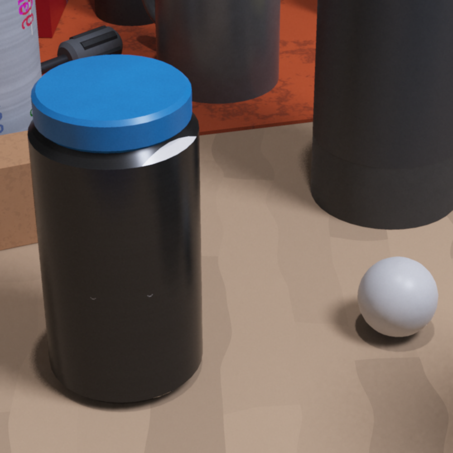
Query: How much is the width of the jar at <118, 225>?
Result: 2.9 inches
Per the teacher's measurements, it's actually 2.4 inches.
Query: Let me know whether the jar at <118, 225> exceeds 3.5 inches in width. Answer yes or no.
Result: no
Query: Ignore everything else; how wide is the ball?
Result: 1.3 inches
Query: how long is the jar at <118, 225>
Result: 5.3 inches
